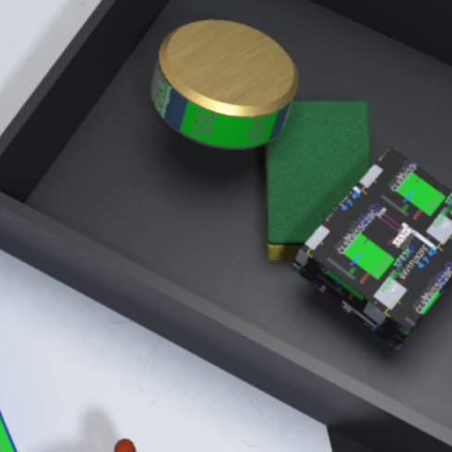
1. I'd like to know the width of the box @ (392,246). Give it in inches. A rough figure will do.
3
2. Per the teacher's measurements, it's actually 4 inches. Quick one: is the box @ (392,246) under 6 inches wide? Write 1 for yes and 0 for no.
1
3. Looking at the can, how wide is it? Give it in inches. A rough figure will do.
4
